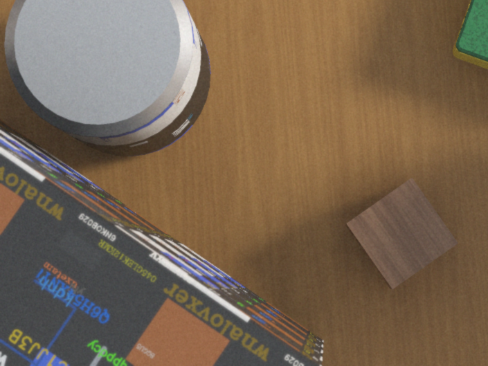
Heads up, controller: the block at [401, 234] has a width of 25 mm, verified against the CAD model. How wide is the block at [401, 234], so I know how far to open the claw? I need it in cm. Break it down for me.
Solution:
Actual size = 2.5 cm (given)
Answer: 2.5 cm
